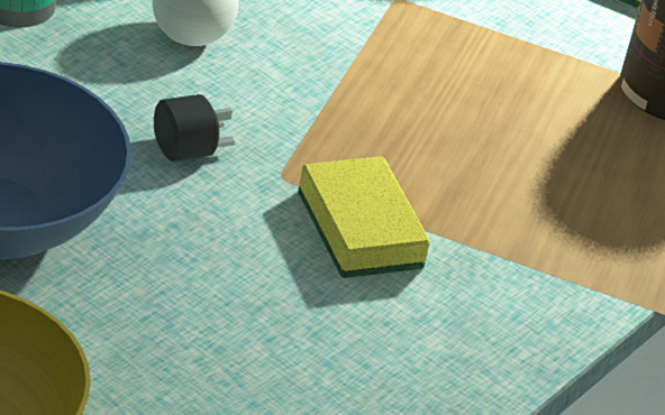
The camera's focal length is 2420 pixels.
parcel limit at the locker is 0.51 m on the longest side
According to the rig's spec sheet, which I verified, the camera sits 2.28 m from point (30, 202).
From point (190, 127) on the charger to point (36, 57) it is 0.22 m.
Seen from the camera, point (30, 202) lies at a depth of 2.28 m.
